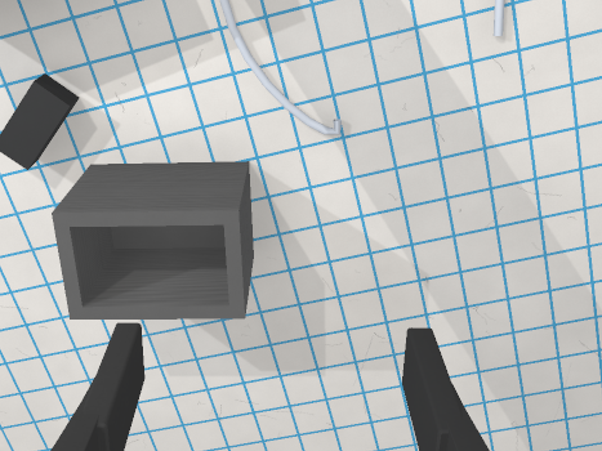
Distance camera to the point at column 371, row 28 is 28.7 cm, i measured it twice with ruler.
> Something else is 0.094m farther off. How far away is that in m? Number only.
0.381
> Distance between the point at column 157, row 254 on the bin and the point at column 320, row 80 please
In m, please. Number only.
0.108
